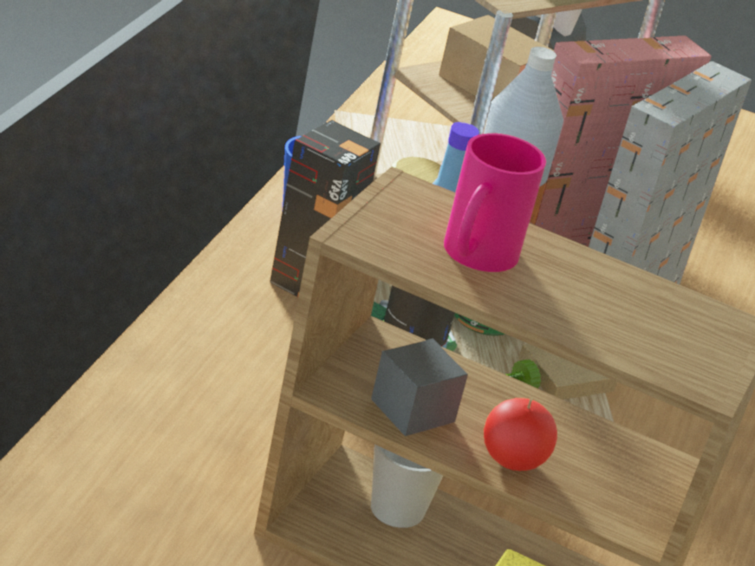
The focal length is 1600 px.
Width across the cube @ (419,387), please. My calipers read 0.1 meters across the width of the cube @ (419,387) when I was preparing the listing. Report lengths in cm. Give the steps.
Physical size = 10.0 cm (as stated)
There's nothing to calculate: the width is 10.0 cm.
